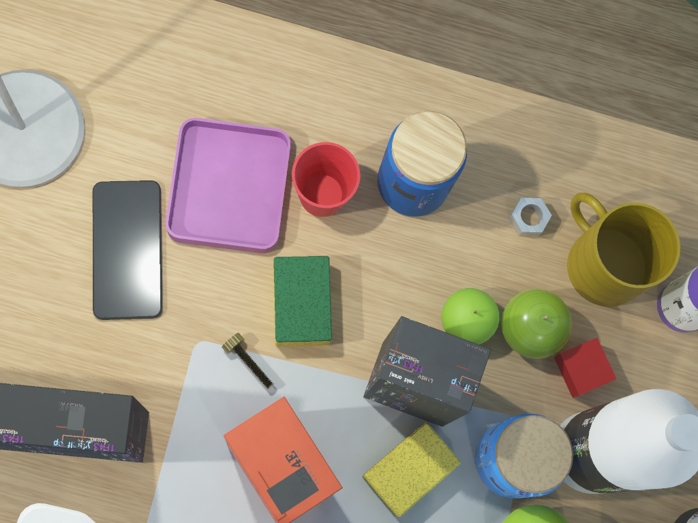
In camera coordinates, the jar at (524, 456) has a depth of 1225 mm.
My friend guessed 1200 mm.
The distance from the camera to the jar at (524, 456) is 1225 mm.
